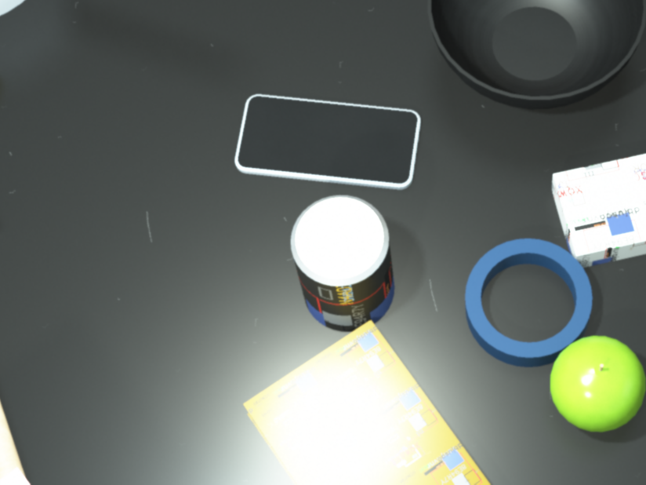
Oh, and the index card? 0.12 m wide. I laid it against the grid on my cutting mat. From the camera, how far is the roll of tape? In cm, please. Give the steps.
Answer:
True size ≈ 10.0 cm
Endpoints: (465, 302), (591, 302)
Apparent size = 591 - 465 = 126 px
Focal length ≈ 1660 px
Depth = focal length * true size / apparent size = 1660 * 10.0 / 126 = 131.7 cm
